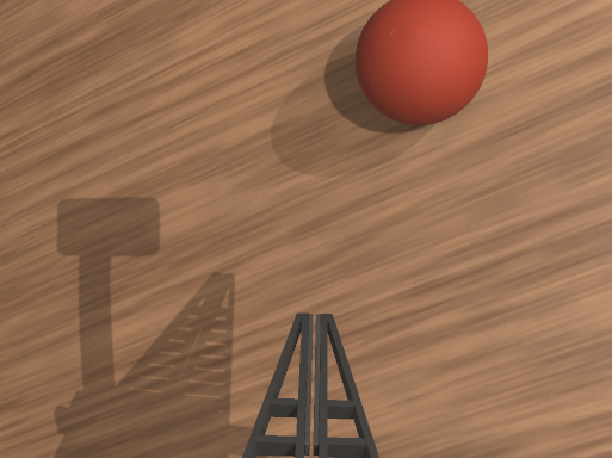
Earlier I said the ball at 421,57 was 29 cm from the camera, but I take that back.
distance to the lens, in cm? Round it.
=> The ball at 421,57 sits about 23 cm away.
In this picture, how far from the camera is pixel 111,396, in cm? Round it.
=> I'd estimate 31 cm.
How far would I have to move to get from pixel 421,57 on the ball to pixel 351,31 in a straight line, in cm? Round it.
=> Roughly 8 cm.
